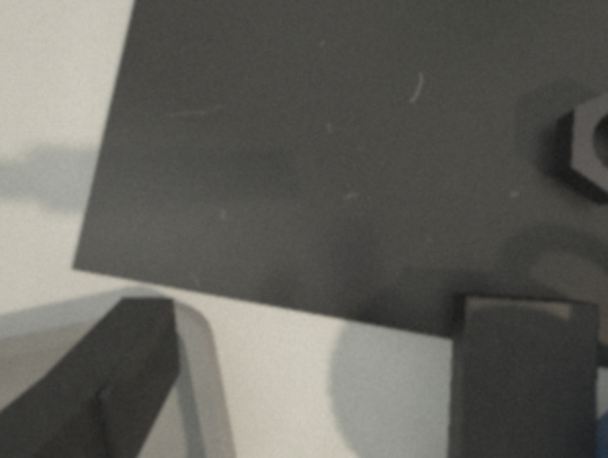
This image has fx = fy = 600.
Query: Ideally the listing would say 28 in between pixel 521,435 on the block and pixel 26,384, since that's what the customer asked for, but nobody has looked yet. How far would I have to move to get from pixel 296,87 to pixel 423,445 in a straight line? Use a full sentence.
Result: Taking depth into account, pixel 296,87 and pixel 423,445 are 5.8 in apart.
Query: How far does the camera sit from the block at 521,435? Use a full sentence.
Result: The distance between the lens and the block at 521,435 is 7.9 in.
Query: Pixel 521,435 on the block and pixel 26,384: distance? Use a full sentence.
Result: In the real scene, pixel 521,435 on the block and pixel 26,384 are separated by 7.2 in, point to point.
